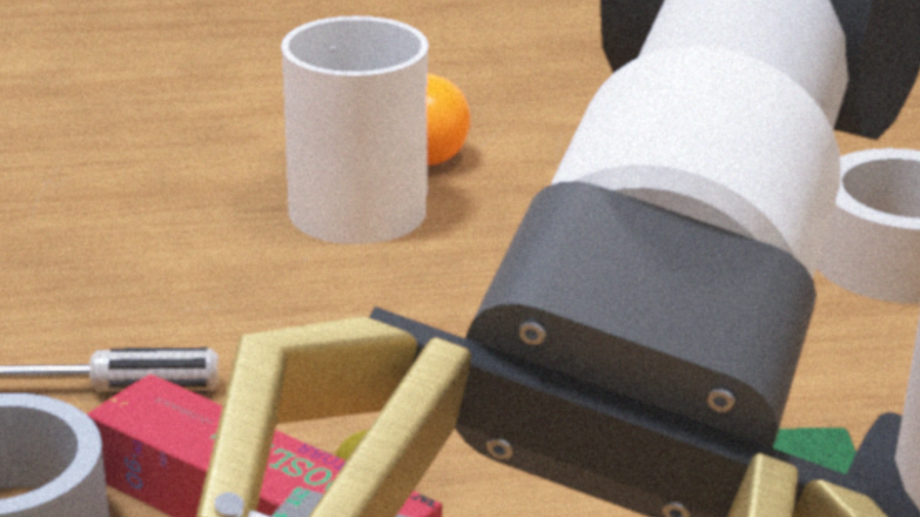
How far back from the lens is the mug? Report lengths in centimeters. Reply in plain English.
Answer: Maybe 106.8 cm.
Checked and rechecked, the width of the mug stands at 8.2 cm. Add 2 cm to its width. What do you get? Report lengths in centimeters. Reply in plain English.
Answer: That comes to 10.2 cm.
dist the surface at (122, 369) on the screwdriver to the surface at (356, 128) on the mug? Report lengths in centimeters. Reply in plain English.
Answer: Straight line: 21.3 cm.
